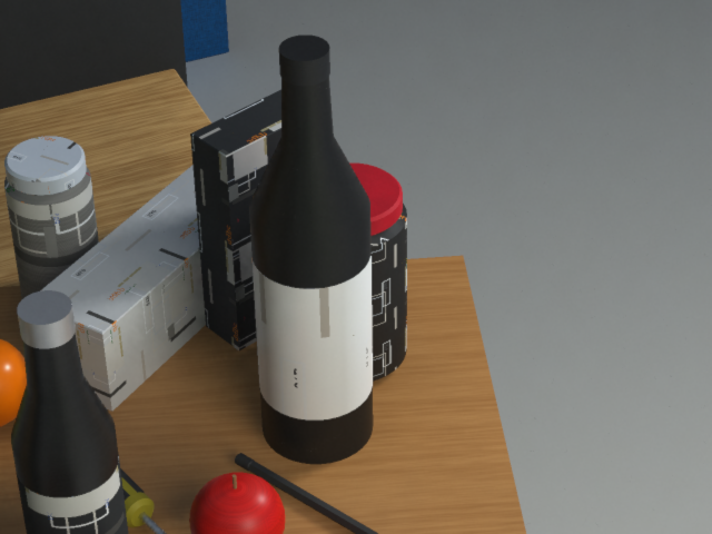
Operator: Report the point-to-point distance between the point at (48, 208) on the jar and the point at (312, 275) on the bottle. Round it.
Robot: ~25 cm
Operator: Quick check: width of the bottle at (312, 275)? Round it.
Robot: ~7 cm
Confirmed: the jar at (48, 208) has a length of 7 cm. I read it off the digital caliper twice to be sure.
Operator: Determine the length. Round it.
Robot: 7 cm
